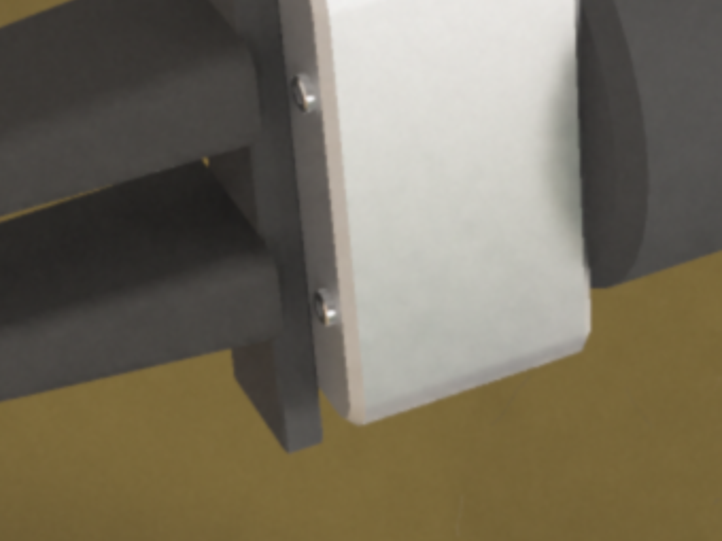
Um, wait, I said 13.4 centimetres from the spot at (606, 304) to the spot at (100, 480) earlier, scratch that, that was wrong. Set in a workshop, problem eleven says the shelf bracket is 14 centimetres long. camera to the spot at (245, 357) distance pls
42.5 centimetres from the camera.
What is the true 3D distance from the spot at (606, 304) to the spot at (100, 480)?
Close to 10.4 centimetres.
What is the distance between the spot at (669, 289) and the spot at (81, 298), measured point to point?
Somewhere around 22.1 centimetres.
